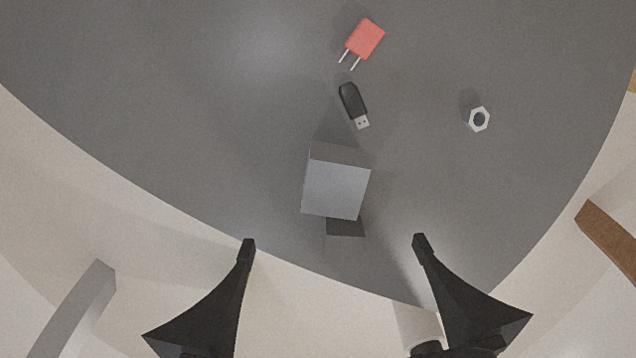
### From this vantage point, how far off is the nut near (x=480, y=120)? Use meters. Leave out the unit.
0.24

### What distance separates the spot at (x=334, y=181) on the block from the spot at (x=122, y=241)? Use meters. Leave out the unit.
1.846

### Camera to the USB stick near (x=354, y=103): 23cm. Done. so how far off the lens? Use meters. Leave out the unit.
0.23

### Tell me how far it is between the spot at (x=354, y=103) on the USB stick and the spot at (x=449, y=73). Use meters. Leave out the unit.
0.106

